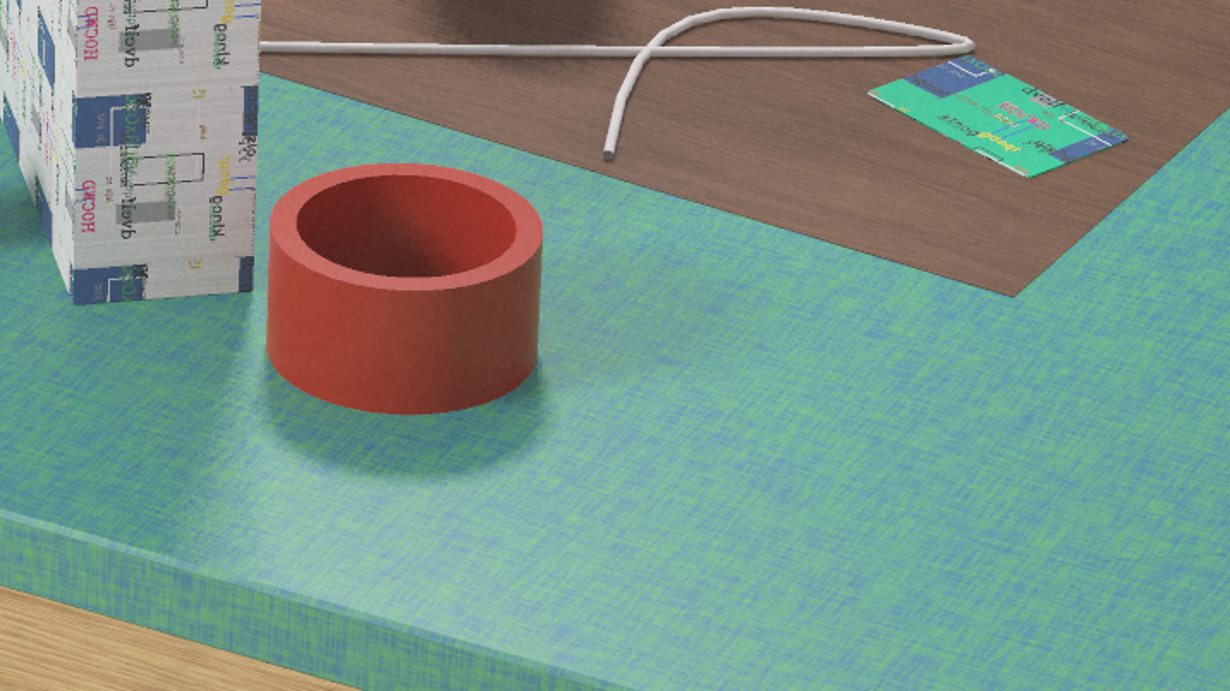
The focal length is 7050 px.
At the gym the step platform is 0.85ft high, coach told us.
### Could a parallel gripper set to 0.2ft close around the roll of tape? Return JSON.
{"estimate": false}

